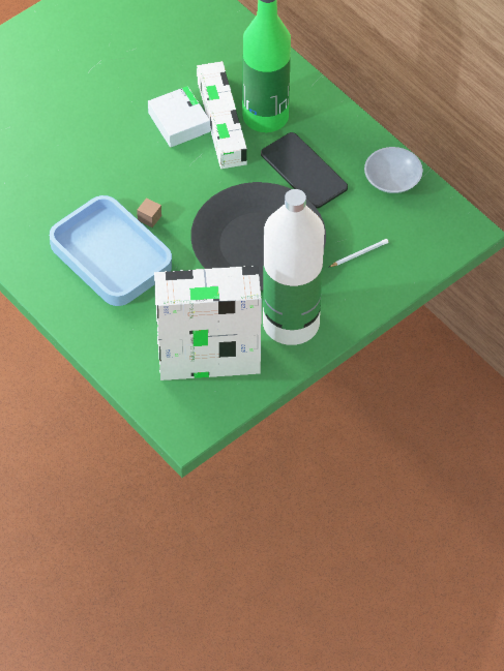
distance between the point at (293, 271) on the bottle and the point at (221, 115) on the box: 0.46 m.
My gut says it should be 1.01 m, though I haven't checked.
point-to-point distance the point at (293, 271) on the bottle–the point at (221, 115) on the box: 0.46 m.
